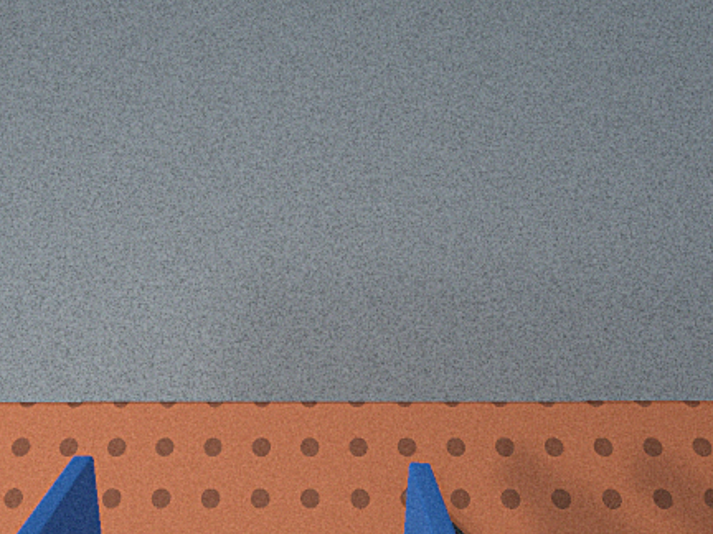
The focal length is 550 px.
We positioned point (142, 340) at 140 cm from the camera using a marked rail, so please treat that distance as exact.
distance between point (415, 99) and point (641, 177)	68.5 cm
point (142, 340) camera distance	140 cm
